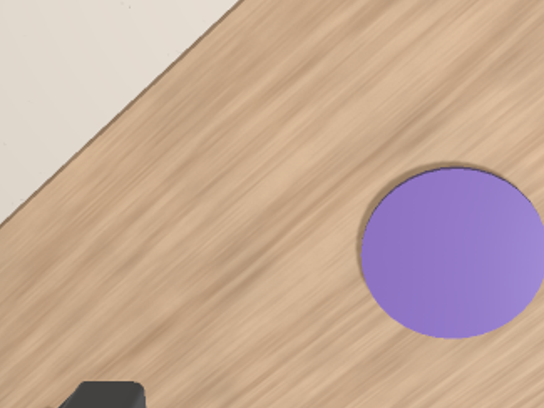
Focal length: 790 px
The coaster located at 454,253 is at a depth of 408 mm.
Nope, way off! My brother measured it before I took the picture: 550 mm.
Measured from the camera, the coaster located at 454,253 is 550 mm away.
